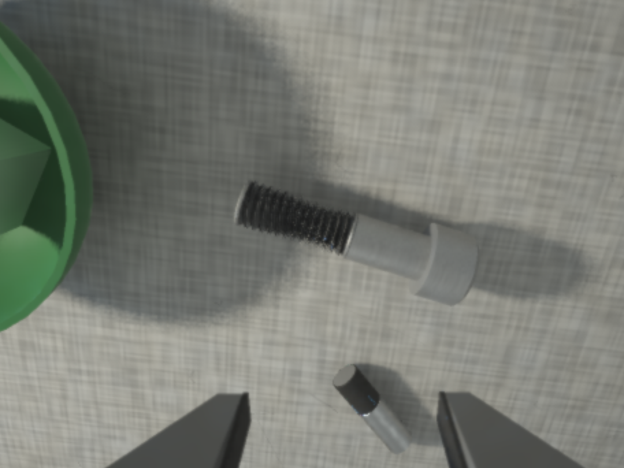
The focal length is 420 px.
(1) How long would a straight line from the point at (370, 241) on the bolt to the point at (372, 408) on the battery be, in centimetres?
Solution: 9.1
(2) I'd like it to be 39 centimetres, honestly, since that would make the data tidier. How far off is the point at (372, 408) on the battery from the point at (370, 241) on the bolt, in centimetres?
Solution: 9.1
